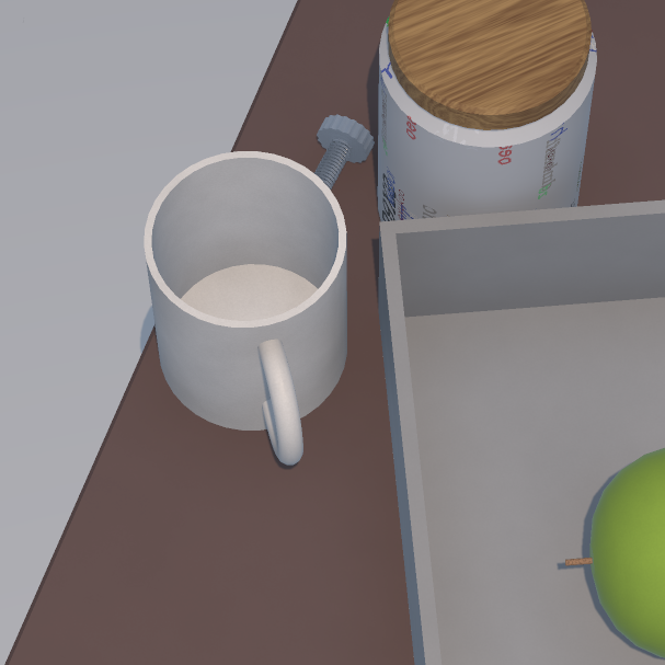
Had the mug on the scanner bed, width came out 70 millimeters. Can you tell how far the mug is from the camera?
1083 millimeters
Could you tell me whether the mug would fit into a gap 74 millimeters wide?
yes
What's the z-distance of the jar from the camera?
975 millimeters
